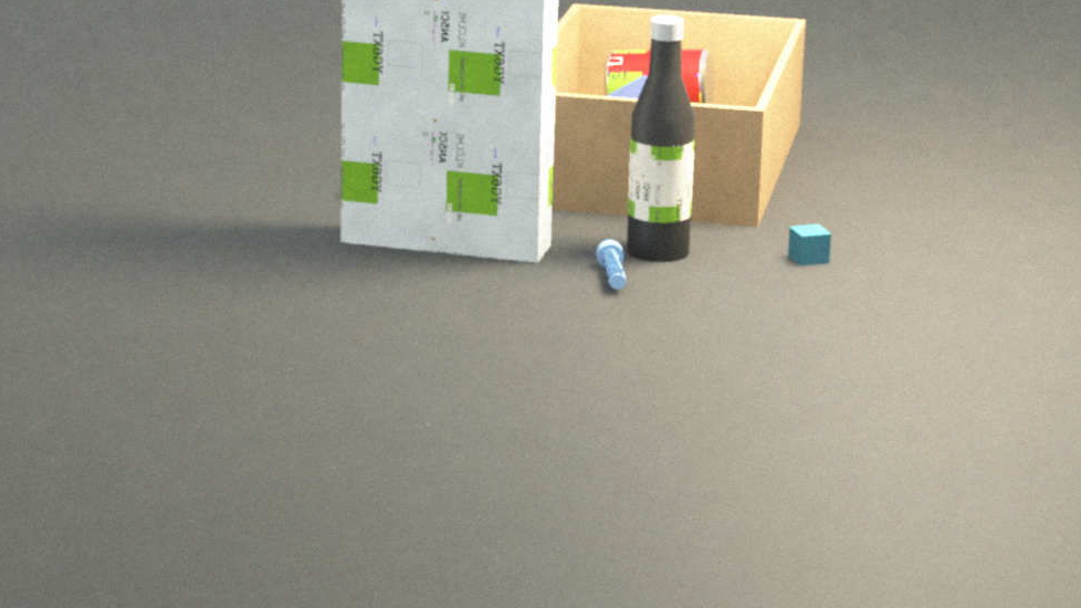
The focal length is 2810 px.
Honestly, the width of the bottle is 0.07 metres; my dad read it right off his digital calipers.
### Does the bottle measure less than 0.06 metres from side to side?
No

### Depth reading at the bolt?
Approx. 3.15 metres

